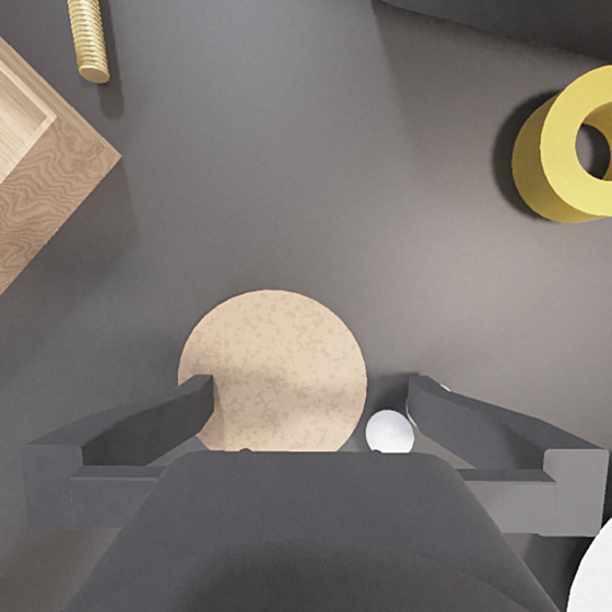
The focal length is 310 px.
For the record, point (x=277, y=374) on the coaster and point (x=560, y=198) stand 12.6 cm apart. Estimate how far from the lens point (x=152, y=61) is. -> That's 12.7 cm.
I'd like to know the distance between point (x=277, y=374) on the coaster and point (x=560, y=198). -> 12.6 cm, going by the figure you gave.
